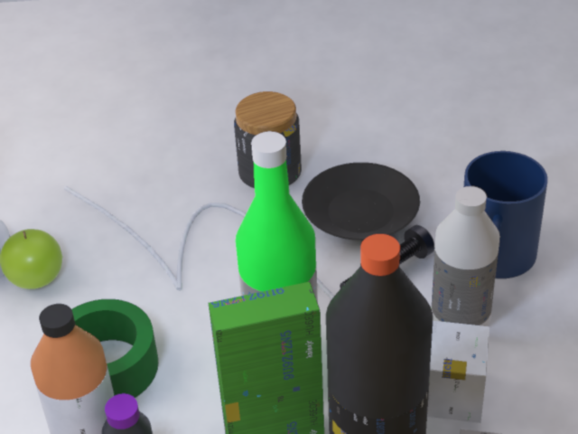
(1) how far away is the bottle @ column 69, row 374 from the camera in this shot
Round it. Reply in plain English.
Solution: The distance between the lens and the bottle @ column 69, row 374 is 40 inches.
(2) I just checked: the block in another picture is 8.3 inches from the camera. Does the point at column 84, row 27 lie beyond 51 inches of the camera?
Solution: Yep
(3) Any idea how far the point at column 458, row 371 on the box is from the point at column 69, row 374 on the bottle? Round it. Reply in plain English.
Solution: Going straight from the point at column 458, row 371 on the box to the point at column 69, row 374 on the bottle covers 14 inches.
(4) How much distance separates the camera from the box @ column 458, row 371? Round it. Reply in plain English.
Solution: The camera sees the box @ column 458, row 371 at a depth of 43 inches.
